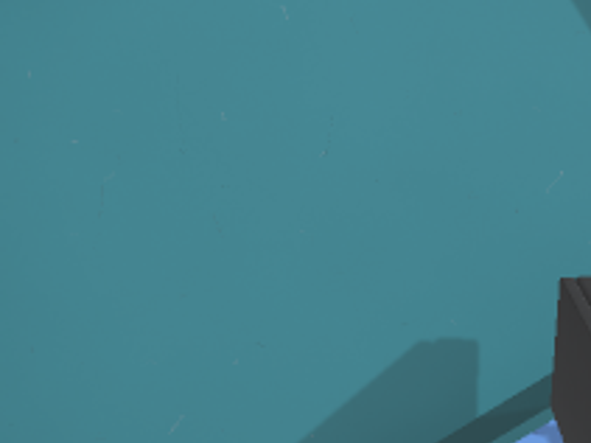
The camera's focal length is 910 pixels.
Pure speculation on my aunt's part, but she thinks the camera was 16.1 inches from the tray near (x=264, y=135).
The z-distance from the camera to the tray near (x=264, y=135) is 5.5 inches.
